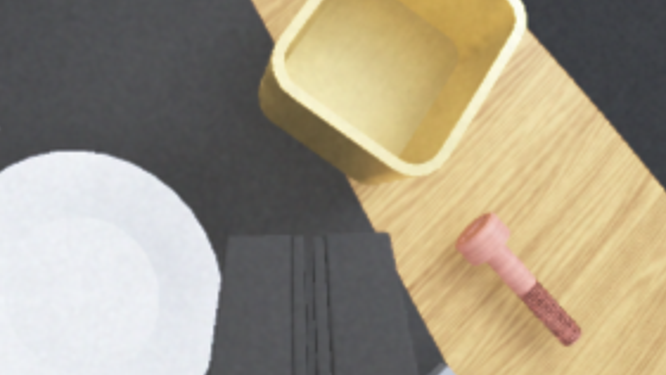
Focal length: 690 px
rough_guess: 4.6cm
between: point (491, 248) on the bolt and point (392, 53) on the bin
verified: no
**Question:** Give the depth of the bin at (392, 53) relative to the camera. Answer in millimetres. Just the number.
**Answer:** 408

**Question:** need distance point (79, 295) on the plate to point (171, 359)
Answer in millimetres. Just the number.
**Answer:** 63

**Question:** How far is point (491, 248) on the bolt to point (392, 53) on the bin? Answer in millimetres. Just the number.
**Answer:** 129

